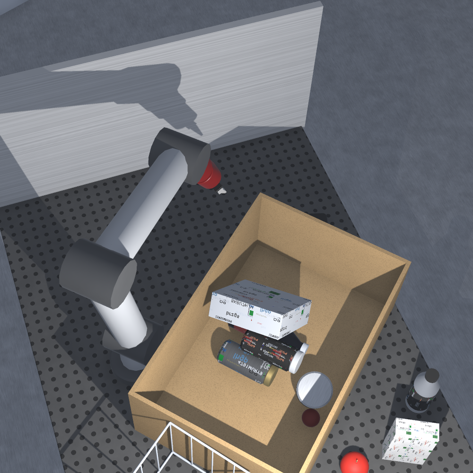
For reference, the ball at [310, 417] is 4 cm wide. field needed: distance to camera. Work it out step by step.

True span = 4.0 cm (your figure)
Edges: (302, 417), (319, 417)
Apparent span = 319 − 302 = 17 px
Focal length ≈ 850 px
Depth = focal length × true span / apparent span = 850 × 4.0 / 17 = 200.0 cm
